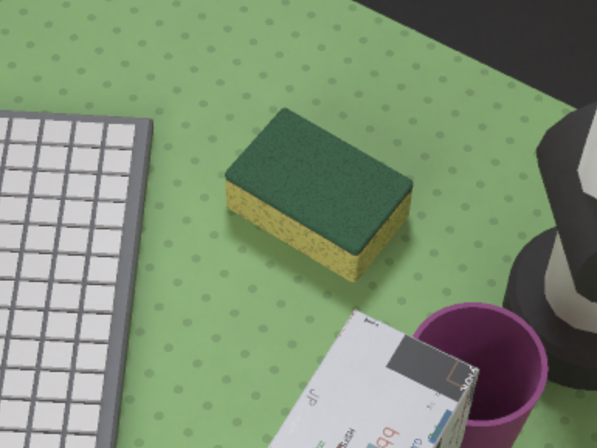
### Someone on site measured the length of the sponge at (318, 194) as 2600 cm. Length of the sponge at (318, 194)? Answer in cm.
I think there's been a mix-up: it looks like 9.9 cm, not 2600 cm.

